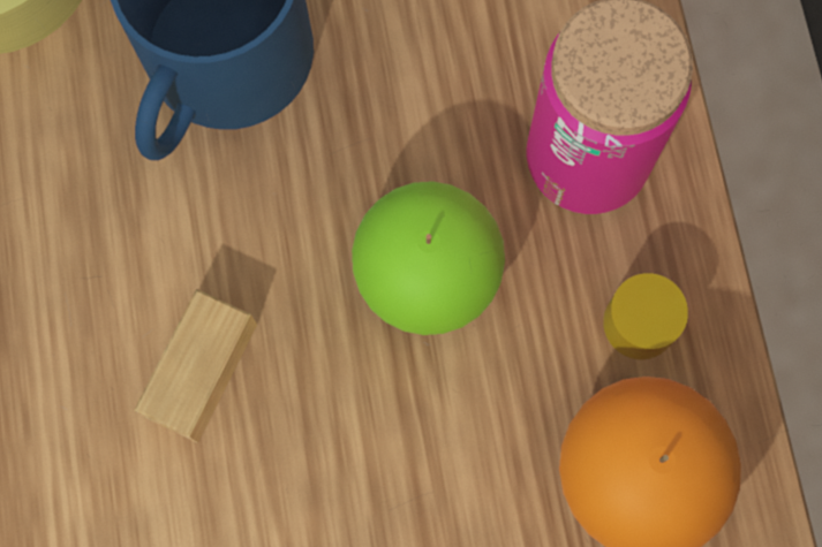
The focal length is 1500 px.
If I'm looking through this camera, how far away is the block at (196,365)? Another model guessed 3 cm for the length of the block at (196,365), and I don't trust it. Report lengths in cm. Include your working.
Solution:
True size ≈ 6.4 cm
Opposite edges: (166, 426), (227, 303)
Apparent size = √((227 − 166)² + (426 − 303)²) = 137 px
Depth = focal length × true size / apparent size = 1500 × 6.4 / 137 = 70.1 cm
